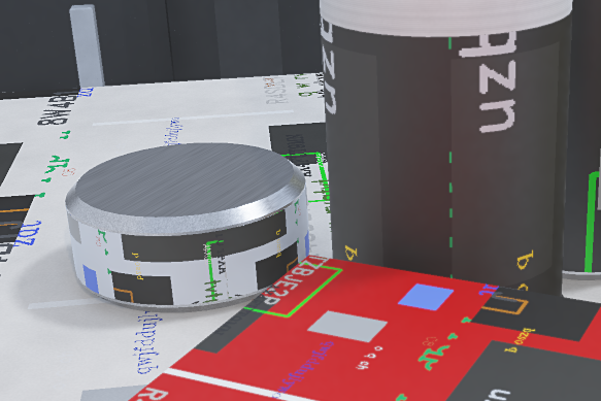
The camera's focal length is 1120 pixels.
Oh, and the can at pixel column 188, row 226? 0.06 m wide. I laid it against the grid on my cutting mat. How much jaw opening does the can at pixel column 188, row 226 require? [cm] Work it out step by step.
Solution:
Actual size ≈ 6.0 cm, as given
No estimate is needed, so the answer is 6.0 cm.
